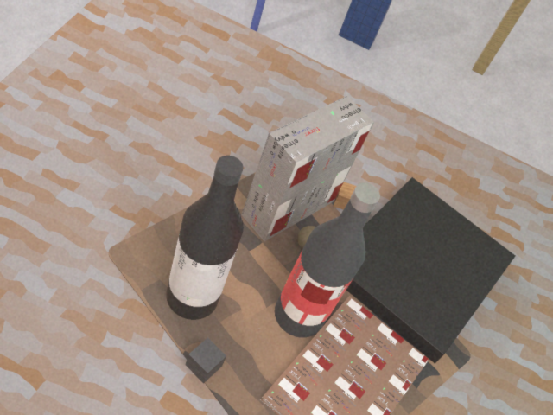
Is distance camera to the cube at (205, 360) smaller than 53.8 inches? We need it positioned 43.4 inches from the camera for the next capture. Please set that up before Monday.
yes
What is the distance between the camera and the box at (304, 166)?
37.8 inches
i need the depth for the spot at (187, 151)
45.7 inches
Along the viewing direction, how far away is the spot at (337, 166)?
41.3 inches
